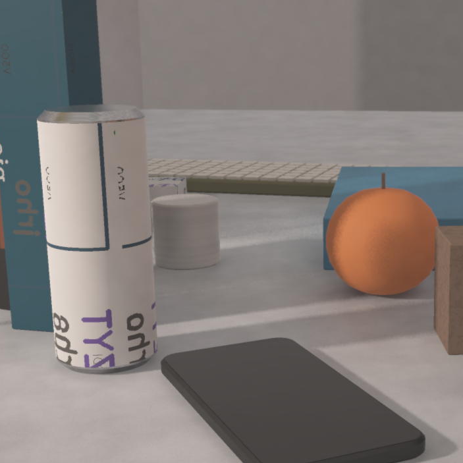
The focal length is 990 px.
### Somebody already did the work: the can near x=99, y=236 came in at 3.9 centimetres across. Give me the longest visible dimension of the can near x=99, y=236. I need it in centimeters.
10.3

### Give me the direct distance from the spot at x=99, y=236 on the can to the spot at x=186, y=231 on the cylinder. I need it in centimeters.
16.9

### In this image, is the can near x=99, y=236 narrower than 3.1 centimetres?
no

